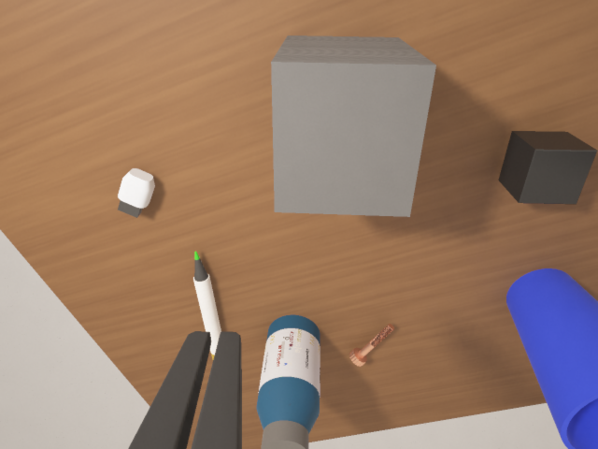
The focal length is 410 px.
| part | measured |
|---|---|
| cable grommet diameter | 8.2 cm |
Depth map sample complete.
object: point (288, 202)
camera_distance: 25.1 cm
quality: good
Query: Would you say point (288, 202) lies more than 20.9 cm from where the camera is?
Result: Yes
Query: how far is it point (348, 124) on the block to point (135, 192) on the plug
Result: 22.4 cm
